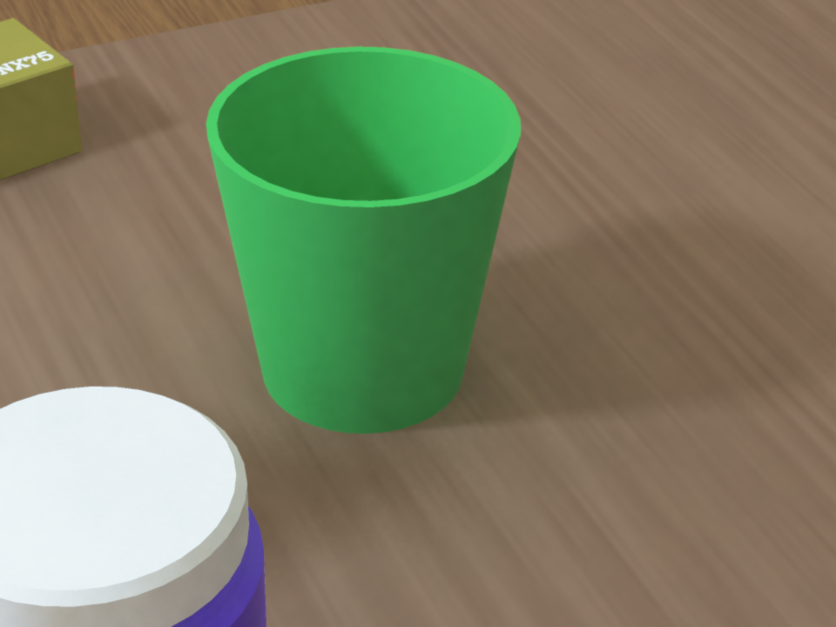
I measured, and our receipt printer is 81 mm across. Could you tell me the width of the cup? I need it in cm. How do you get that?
Depth ≈ 51.9 cm
Edges: (223, 205), (487, 268)
Size in pixels = √((487 − 223)² + (268 − 205)²) = 271 px
Focal length ≈ 1850 px
Real size = depth × size in pixels ÷ focal length = 51.9 × 271 ÷ 1850 = 7.6 cm
